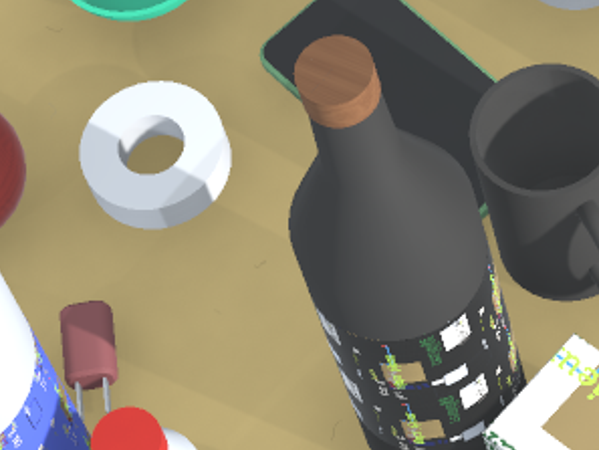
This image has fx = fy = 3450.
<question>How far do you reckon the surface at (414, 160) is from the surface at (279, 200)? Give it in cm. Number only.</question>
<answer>27</answer>
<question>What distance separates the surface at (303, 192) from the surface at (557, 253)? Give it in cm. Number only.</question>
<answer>19</answer>
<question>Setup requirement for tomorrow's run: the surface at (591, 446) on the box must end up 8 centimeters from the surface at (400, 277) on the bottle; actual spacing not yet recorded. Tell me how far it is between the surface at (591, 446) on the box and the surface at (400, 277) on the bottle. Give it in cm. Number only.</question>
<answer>15</answer>
